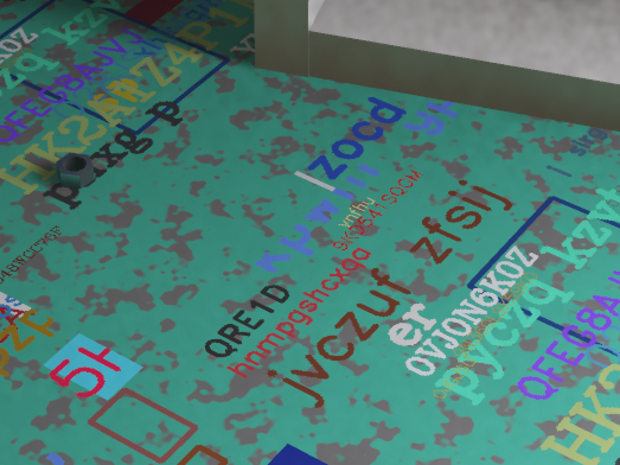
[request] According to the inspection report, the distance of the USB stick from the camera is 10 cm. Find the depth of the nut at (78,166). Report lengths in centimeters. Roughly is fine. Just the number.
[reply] 55
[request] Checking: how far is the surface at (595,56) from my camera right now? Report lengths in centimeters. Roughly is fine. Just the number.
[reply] 57
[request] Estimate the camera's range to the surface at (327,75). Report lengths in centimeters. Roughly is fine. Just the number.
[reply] 59
